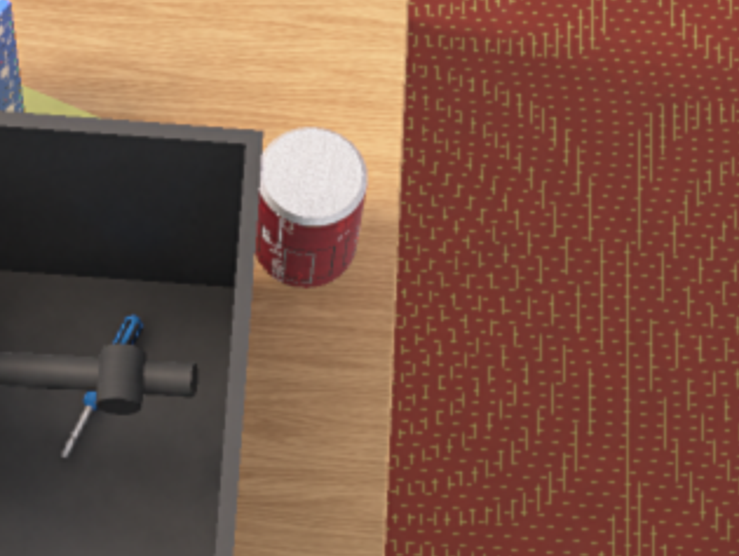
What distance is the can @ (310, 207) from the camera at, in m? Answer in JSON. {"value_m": 1.54}
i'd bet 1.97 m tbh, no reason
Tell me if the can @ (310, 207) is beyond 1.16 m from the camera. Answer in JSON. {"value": true}
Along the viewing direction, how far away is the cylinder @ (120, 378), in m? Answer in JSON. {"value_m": 1.45}
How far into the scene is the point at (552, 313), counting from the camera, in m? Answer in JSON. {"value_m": 2.54}
